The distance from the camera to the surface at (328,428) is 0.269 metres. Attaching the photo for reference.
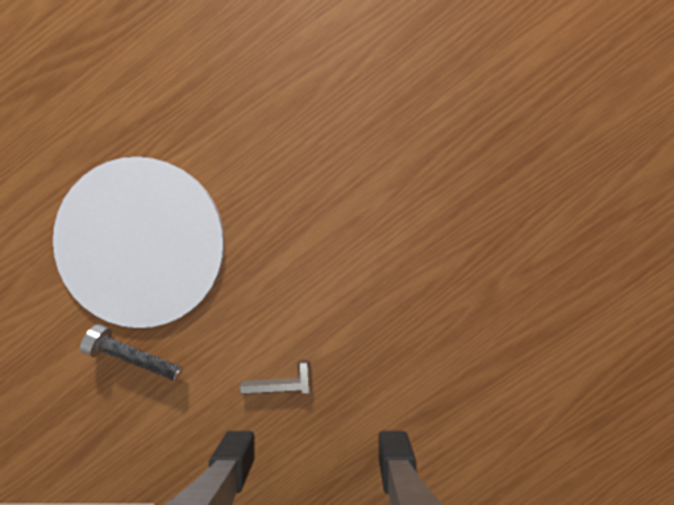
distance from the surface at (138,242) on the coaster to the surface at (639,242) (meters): 0.332
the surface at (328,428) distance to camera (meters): 0.269
